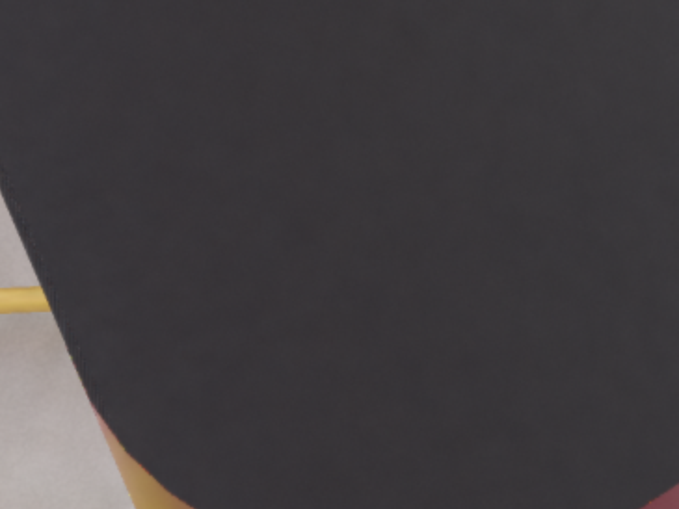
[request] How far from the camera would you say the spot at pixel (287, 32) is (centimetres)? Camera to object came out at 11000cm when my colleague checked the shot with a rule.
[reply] That 11000cm doesn't fit this picture. I'd estimate 41.3cm.
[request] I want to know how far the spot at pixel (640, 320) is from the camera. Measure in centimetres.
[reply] 45.8cm.
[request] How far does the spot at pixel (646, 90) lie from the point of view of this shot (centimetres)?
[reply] 42.6cm.
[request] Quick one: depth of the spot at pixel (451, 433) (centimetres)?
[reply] 46.2cm.
